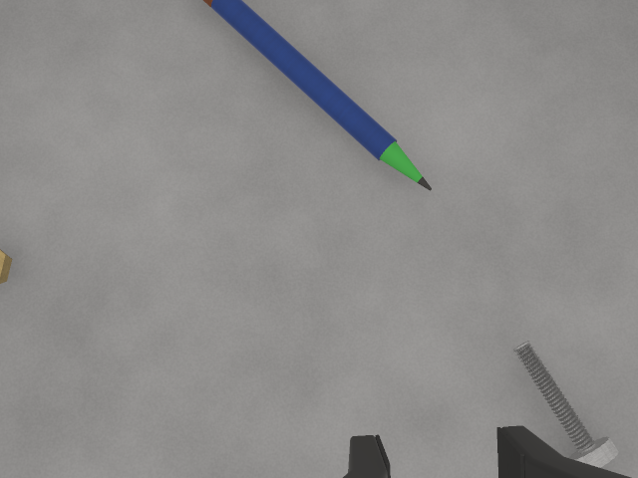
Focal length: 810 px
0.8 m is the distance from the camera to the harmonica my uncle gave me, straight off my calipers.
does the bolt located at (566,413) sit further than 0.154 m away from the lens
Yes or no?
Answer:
Yes.
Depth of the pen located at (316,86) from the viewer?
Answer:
0.269 m.
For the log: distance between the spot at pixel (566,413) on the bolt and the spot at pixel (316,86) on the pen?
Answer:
0.131 m.
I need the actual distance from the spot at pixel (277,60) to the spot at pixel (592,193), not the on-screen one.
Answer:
0.115 m.
